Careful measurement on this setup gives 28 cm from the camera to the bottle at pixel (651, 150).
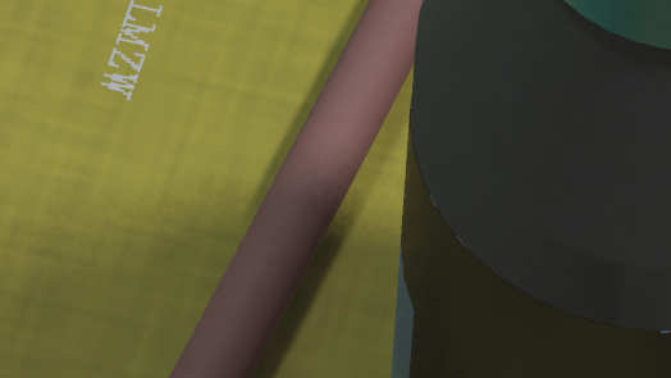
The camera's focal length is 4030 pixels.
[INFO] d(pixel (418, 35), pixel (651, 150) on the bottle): 2 cm
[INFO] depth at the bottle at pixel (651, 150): 28 cm
